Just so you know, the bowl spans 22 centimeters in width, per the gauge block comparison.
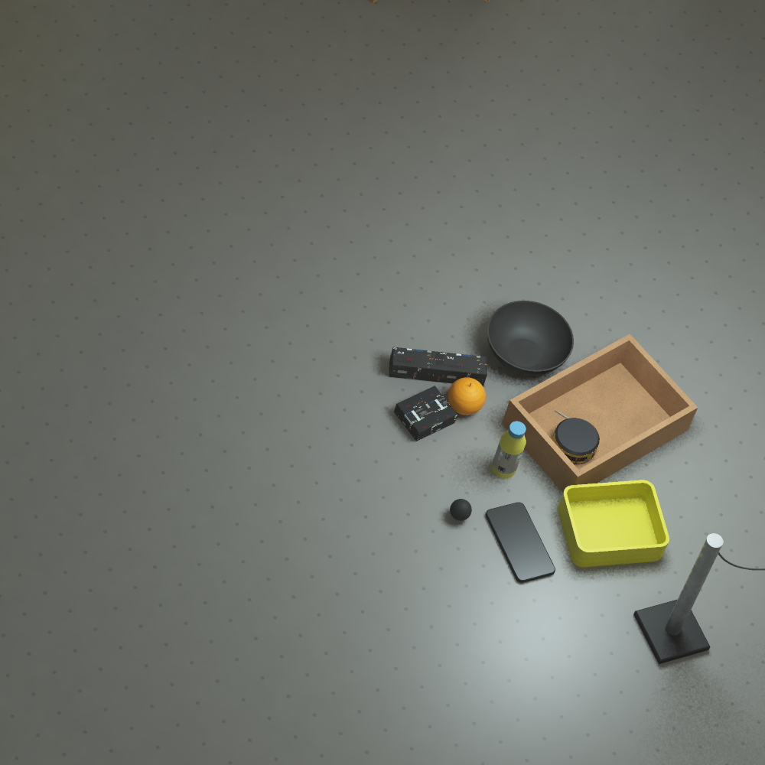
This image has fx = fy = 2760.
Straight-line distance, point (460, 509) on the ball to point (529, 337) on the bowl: 62 centimeters.
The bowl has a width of 22 centimeters.
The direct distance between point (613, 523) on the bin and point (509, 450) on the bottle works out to 32 centimeters.
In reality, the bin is 25 centimeters wide.
